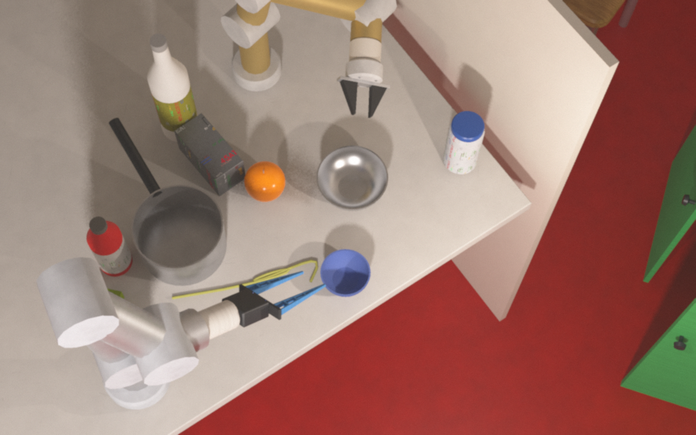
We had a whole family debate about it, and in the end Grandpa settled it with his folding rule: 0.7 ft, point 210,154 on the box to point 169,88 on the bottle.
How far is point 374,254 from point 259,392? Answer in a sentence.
I get 3.6 ft.
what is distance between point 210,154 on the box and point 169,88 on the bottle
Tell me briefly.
Straight line: 0.7 ft.
